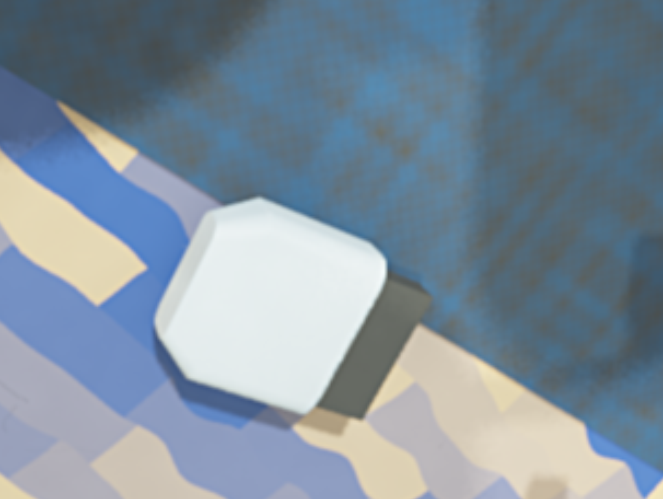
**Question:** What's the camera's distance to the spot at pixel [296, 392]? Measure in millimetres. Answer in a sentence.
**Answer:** That's 125 mm.

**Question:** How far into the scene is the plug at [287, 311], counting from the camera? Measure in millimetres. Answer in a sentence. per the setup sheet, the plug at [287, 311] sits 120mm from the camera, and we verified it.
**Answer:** The camera is 120 mm from the plug at [287, 311].

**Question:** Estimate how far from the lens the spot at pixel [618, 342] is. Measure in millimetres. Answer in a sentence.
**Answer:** The camera is 156 mm from the spot at pixel [618, 342].

